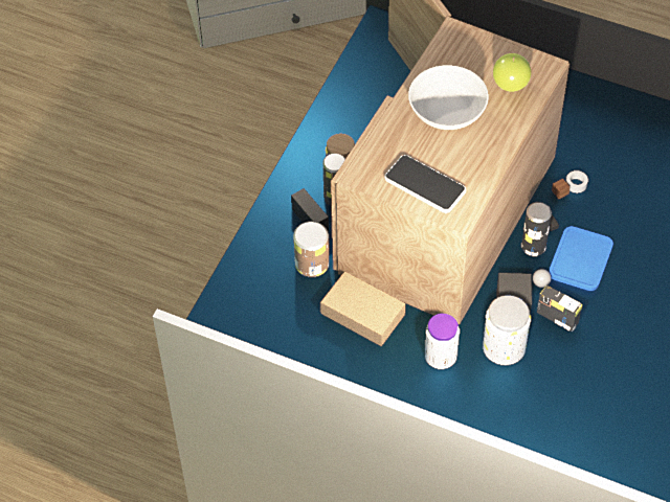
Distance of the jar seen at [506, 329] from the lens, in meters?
3.35 metres
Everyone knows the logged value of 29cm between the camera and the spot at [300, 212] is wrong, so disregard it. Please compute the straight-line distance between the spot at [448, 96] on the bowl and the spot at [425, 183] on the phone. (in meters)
0.24 metres
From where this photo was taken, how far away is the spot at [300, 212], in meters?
3.65 metres
